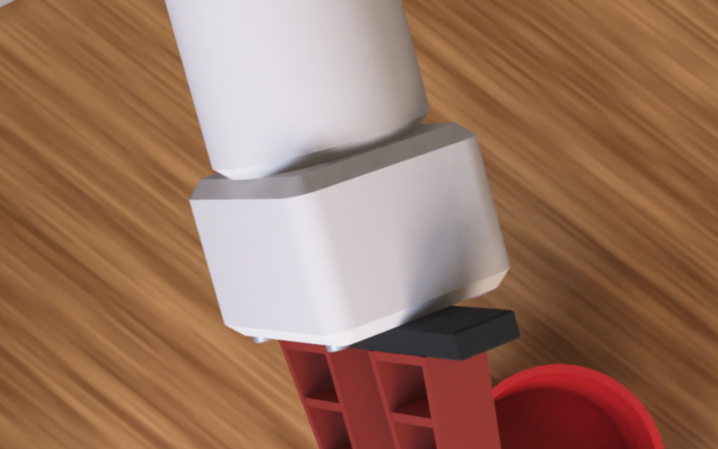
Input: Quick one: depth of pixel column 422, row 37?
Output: around 0.845 m
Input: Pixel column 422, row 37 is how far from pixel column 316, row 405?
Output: around 0.388 m
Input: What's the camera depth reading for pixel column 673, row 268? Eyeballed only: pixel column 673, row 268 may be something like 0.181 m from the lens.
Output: around 0.832 m
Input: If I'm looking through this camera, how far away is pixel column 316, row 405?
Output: around 0.477 m
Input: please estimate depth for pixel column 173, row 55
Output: around 0.843 m
